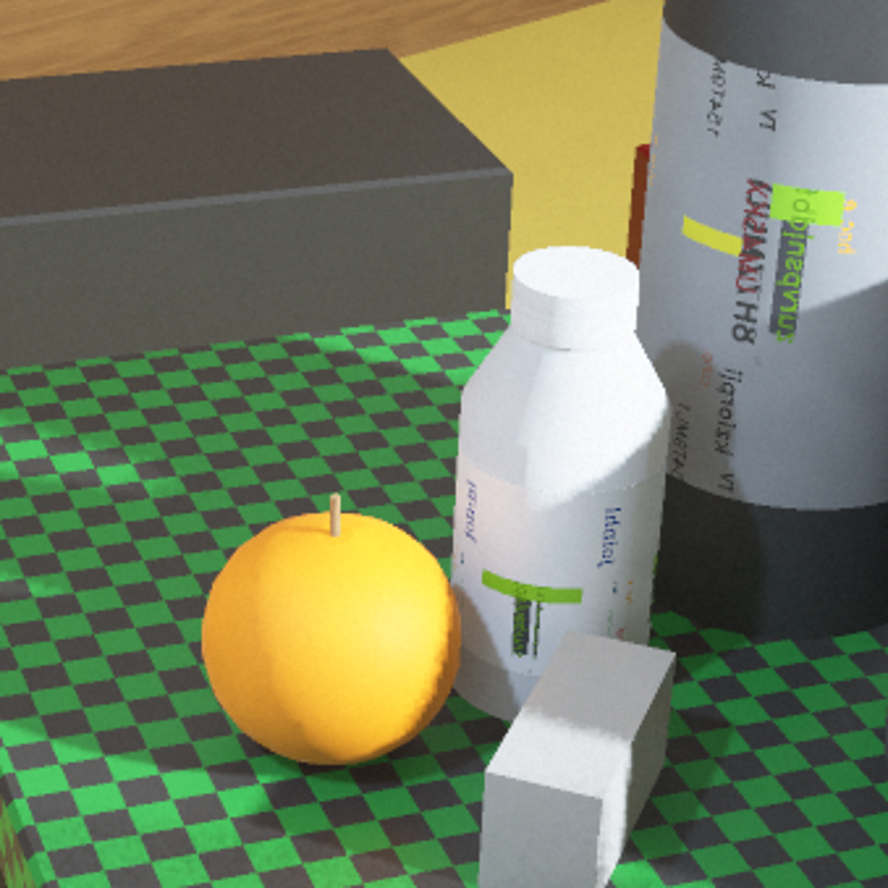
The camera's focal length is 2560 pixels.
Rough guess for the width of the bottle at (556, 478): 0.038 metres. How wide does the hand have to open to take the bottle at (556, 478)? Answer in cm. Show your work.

Depth ≈ 62.2 cm
Endpoints: (455, 477), (662, 493)
Size in pixels = √((662 - 455)² + (493 - 477)²) = 208 px
Physical size = depth · size in pixels / focal length = 62.2 · 208 / 2560 = 5.1 cm
